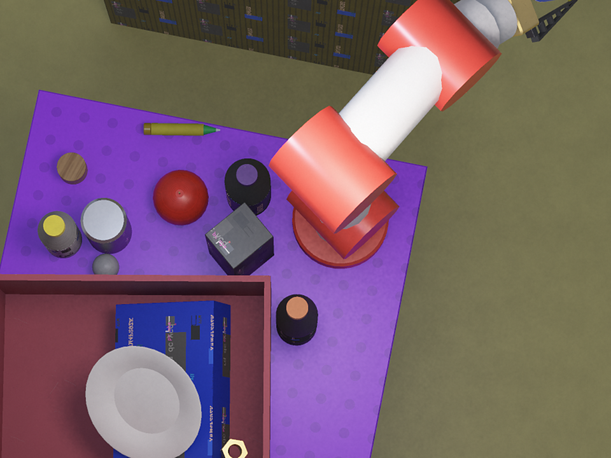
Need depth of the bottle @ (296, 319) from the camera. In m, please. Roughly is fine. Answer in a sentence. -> In camera coordinates, the bottle @ (296, 319) has a depth of 3.2m.
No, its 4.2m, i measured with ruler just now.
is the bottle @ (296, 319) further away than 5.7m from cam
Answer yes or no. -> no
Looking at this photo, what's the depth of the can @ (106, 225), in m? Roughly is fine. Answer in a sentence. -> Relative to the camera, the can @ (106, 225) sits at a depth of 4.3m.
